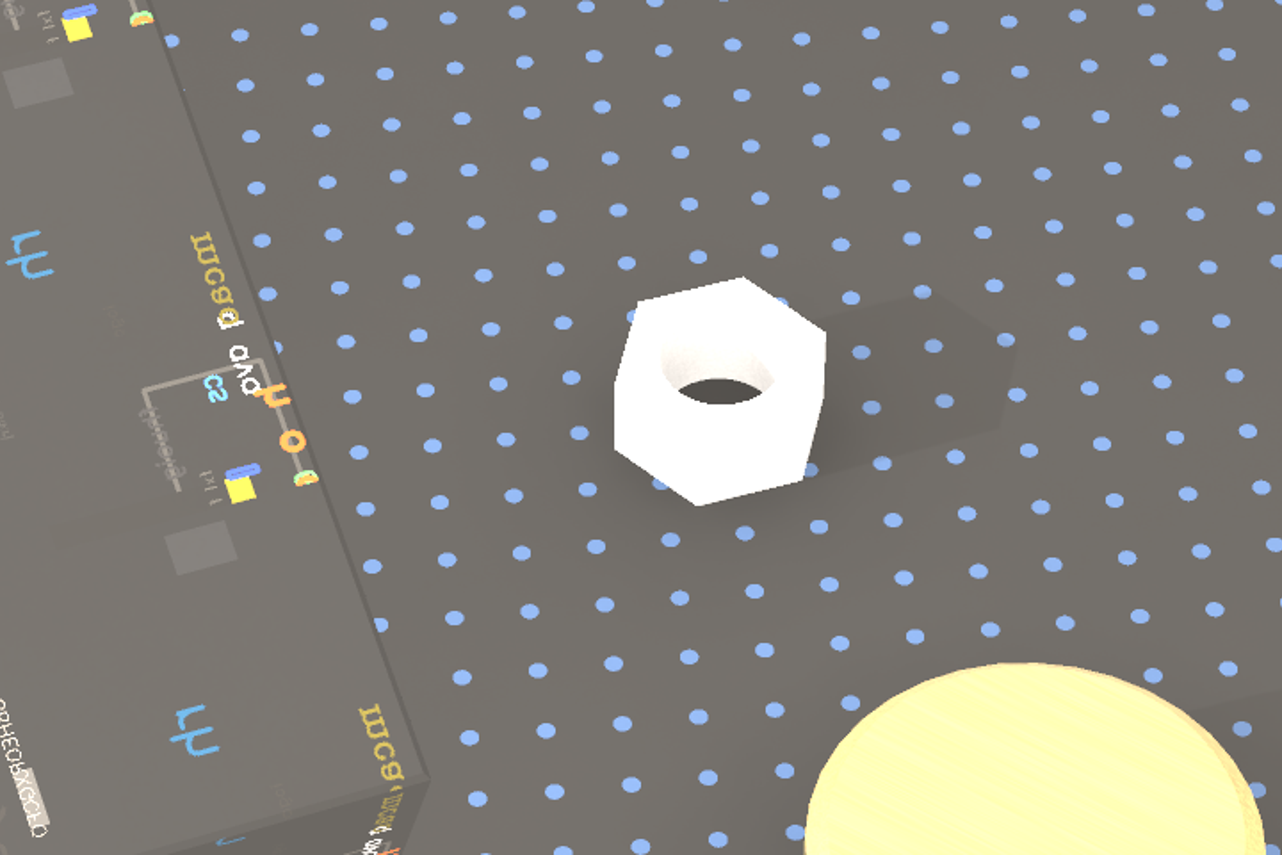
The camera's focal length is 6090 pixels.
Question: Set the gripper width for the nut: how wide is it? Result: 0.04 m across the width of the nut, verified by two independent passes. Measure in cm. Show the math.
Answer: Real size ≈ 4.0 cm, as given
So the width is 4.0 cm.
